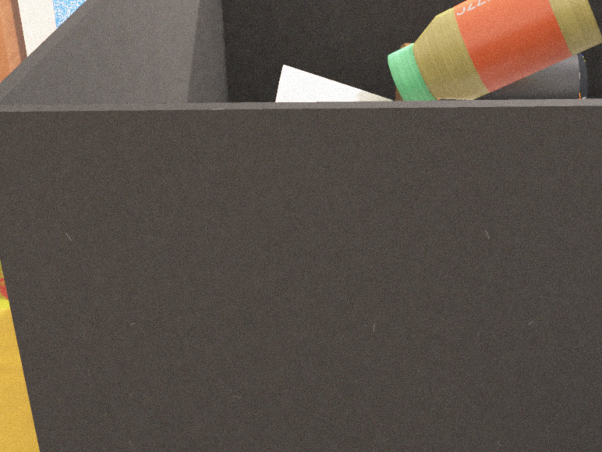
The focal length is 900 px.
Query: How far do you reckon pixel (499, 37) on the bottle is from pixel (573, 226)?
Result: 23.7cm
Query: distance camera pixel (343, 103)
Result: 18.4cm
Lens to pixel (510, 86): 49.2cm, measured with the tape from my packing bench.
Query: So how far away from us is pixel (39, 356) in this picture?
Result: 21.1cm
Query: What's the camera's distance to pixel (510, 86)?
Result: 49.2cm
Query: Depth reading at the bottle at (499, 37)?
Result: 41.1cm
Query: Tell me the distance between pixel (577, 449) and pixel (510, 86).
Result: 30.6cm
